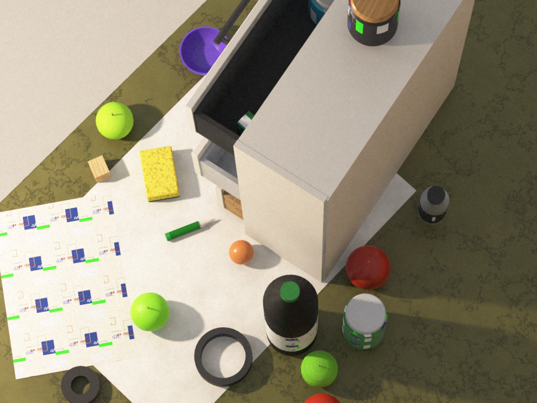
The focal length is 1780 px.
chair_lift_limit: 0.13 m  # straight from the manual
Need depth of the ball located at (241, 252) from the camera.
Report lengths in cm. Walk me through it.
True size ≈ 4.1 cm
Edges: (232, 260), (249, 243)
Size in pixels = √((249 - 232)² + (260 - 243)²) = 24 px
Depth = focal length · true size / size in pixels = 1780 · 4.1 / 24 = 304.1 cm
